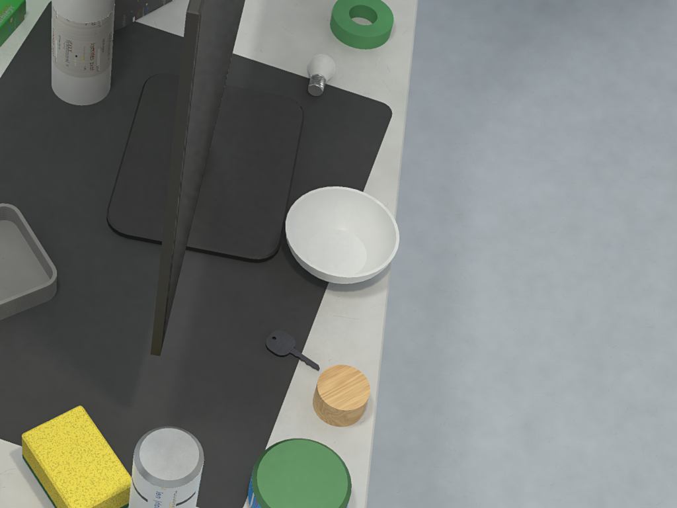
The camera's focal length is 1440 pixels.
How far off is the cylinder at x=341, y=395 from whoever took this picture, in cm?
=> 127.4 cm from the camera.
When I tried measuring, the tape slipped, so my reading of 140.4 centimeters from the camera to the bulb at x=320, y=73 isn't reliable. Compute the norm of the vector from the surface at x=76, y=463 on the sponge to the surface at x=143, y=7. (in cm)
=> approx 57.2 cm
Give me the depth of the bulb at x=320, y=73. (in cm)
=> Roughly 152 cm.
